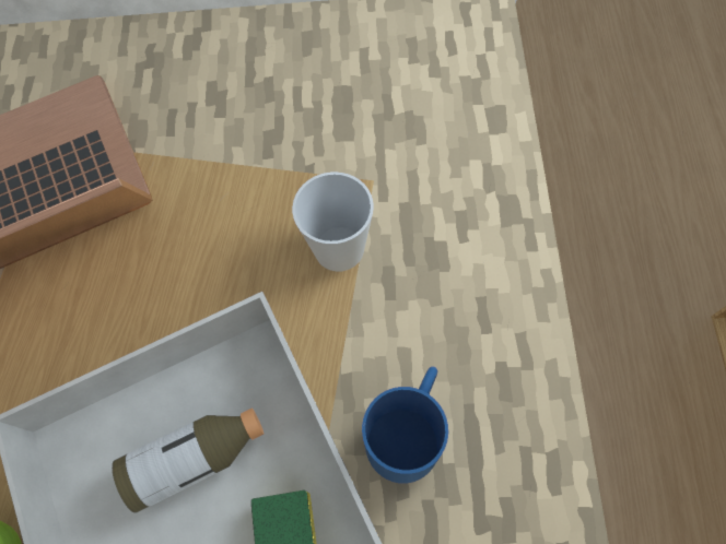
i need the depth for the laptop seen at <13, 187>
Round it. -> Around 32 inches.
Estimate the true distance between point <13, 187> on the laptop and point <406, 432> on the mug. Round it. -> Around 23 inches.
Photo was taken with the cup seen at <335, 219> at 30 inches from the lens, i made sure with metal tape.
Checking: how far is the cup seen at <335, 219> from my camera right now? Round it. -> 30 inches.
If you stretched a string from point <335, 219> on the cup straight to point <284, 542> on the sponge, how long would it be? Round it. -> Around 14 inches.
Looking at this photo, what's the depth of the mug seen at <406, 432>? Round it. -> Around 27 inches.
